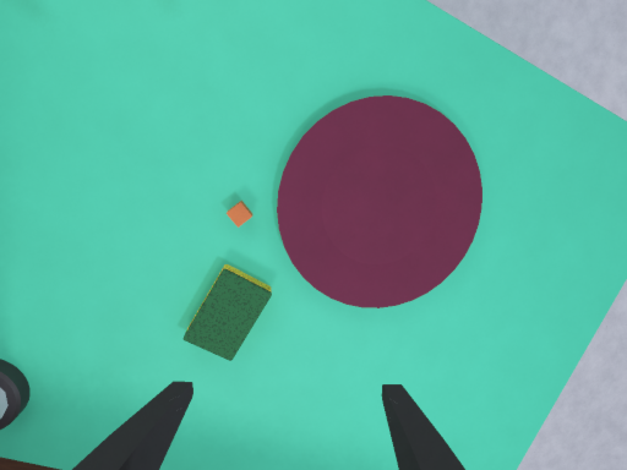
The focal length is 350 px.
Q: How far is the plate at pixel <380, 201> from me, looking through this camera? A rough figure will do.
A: Roughly 43 cm
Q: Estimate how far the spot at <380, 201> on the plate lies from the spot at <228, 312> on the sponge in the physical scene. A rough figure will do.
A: Roughly 23 cm
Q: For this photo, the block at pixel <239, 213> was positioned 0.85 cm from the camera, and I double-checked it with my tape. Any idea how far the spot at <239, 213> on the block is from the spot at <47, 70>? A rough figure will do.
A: Roughly 24 cm
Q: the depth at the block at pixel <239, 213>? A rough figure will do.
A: About 40 cm, going by the photo. Is 0.85 cm a typo?
